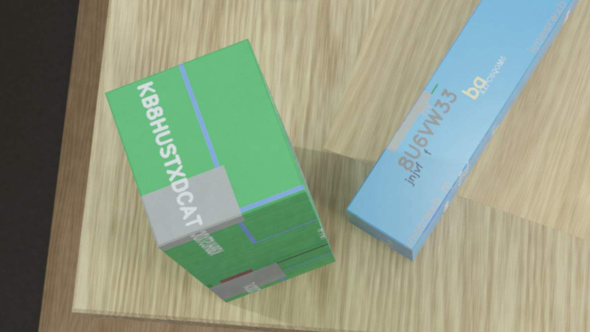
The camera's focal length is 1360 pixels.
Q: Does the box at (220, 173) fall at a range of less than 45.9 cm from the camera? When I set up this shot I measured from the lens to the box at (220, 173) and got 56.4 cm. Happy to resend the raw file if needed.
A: No.
